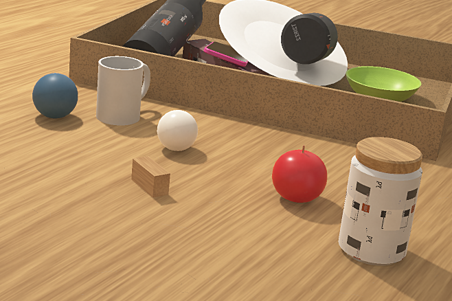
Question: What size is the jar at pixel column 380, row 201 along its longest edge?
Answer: The overall length of the jar at pixel column 380, row 201 works out to 0.141m.

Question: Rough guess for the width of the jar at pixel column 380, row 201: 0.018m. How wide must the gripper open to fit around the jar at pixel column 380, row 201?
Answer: The jar at pixel column 380, row 201 measures 0.075m across.

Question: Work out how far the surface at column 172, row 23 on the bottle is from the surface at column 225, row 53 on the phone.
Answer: The surface at column 172, row 23 on the bottle and the surface at column 225, row 53 on the phone are 0.124m apart.

